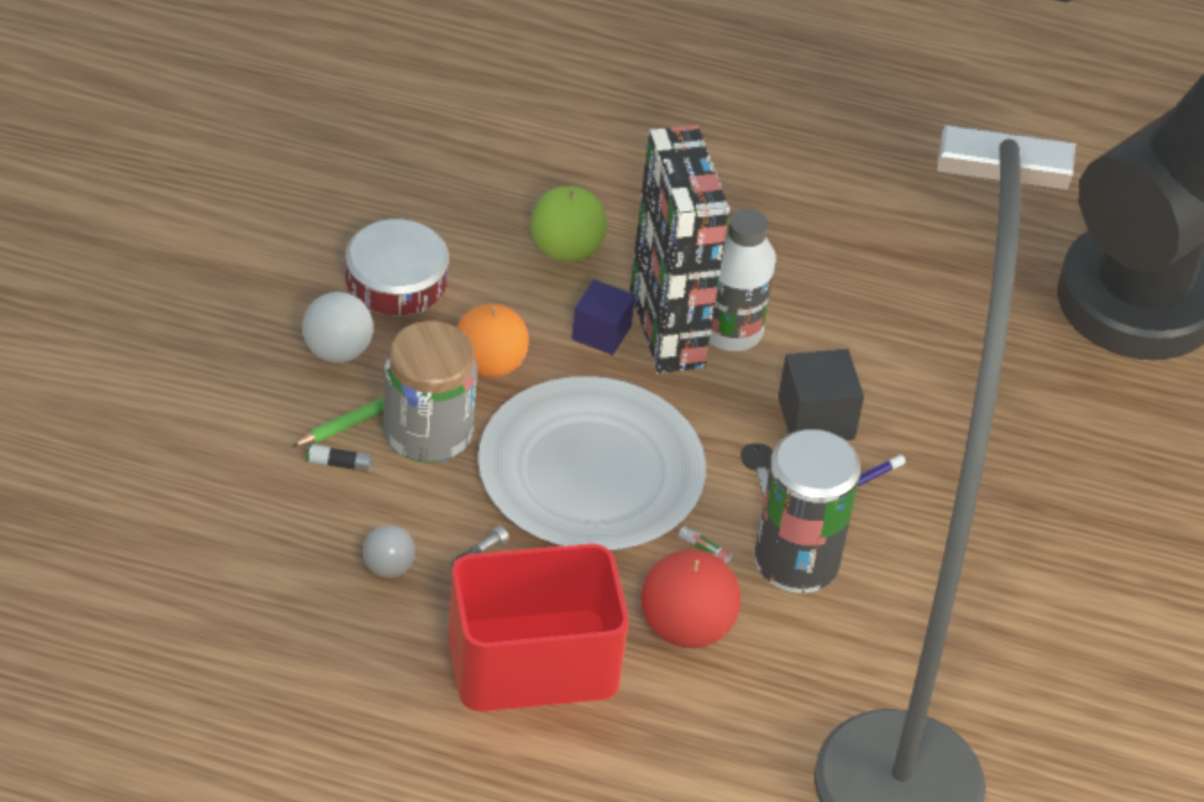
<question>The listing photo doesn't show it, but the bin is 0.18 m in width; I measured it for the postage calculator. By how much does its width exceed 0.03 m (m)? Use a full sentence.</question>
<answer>That comes to 0.15 m.</answer>
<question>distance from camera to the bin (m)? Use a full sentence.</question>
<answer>The camera is separated from the bin by 3.15 m.</answer>
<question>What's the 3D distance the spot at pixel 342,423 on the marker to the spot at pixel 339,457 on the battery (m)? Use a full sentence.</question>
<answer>A straight line from the spot at pixel 342,423 on the marker to the spot at pixel 339,457 on the battery would be 0.05 m long.</answer>
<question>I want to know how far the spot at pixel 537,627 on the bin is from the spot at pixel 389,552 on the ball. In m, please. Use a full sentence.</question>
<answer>The straight-line distance between the spot at pixel 537,627 on the bin and the spot at pixel 389,552 on the ball is 0.17 m.</answer>
